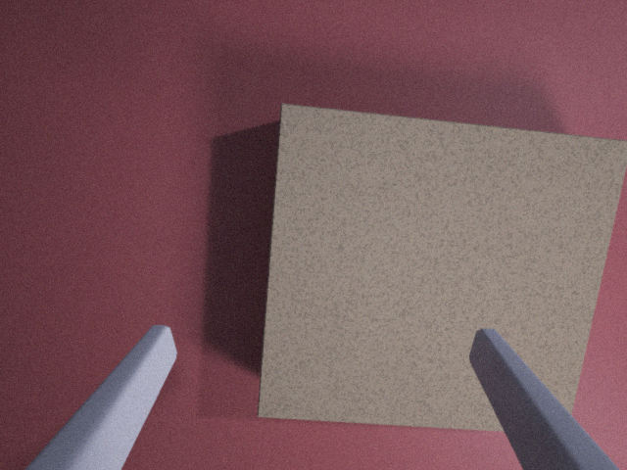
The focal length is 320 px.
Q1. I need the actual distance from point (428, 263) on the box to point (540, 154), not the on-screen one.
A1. 8.6 centimeters or so.

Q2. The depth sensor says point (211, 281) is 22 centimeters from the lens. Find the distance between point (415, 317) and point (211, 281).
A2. I get 13.6 centimeters.

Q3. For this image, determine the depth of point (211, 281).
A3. Using the given value, 22 centimeters.

